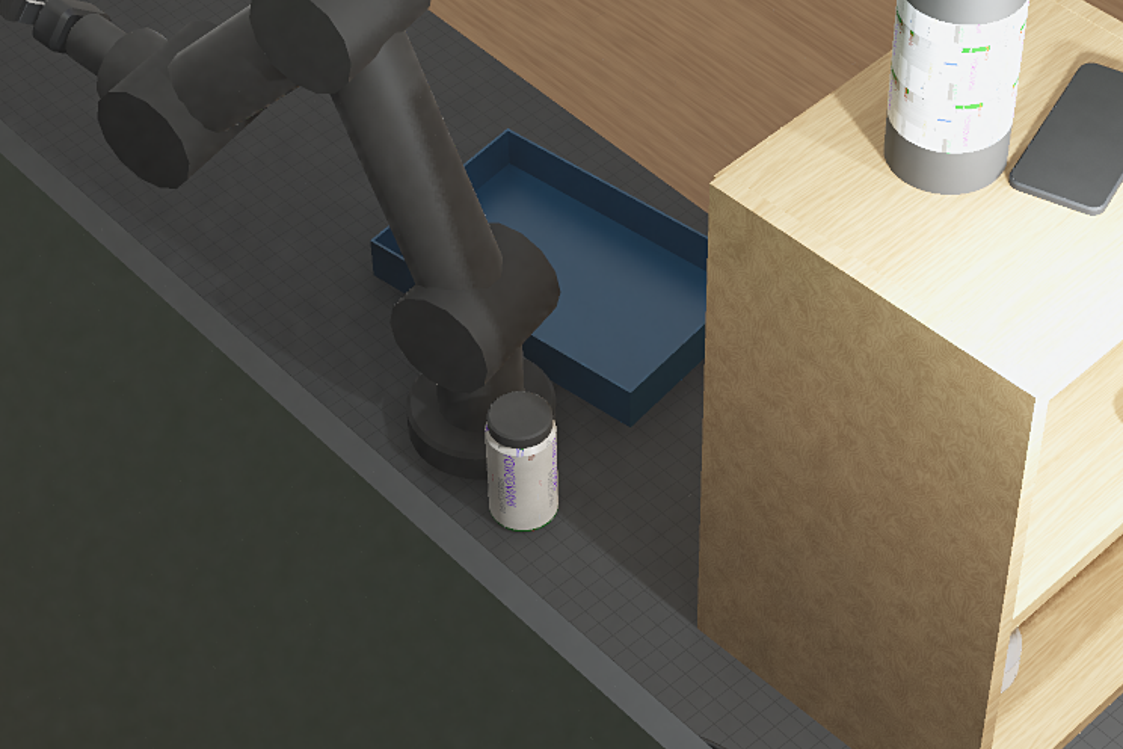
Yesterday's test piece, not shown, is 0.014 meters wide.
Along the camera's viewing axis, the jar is 2.31 meters out.
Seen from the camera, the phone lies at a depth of 1.94 meters.
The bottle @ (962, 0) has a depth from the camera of 1.79 meters.
